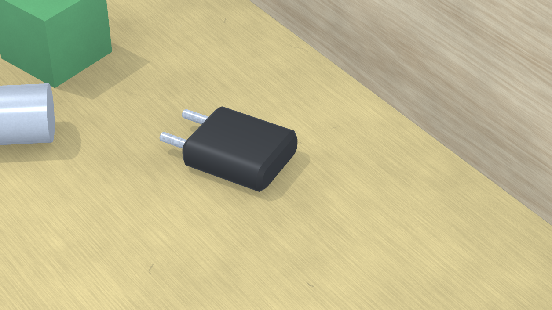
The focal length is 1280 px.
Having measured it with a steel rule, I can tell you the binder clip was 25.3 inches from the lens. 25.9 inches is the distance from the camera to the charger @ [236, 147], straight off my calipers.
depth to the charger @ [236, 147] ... 25.9 inches.
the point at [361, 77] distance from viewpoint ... 30.8 inches.
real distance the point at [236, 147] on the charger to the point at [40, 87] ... 4.3 inches.
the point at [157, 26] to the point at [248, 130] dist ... 5.3 inches.
